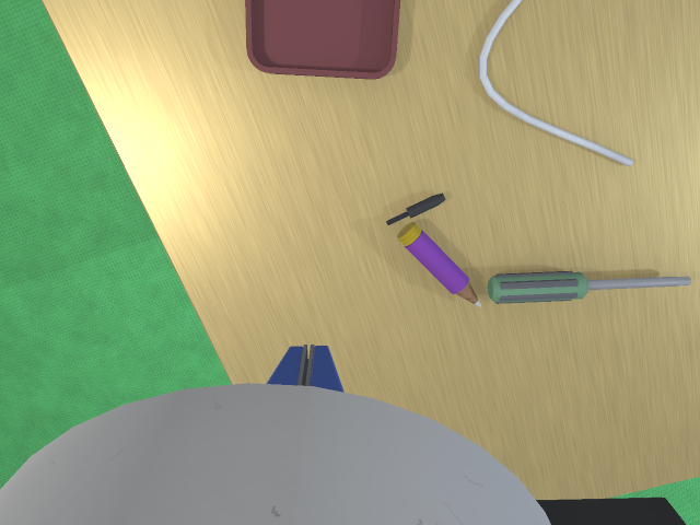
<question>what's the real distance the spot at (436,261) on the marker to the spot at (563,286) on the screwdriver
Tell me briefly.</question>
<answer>Looks like 10.1 centimeters.</answer>
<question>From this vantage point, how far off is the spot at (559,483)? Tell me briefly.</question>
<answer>I'd say 44.7 centimeters.</answer>
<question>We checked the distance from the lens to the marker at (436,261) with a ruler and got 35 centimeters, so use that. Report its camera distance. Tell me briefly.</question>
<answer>It's 35 centimeters.</answer>
